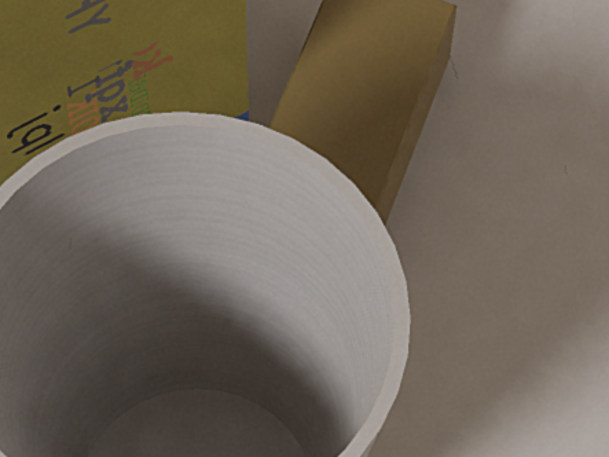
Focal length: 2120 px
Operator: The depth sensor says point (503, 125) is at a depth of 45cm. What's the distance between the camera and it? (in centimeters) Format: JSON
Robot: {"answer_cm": 45}
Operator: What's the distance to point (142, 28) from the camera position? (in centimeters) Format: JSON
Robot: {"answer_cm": 37.9}
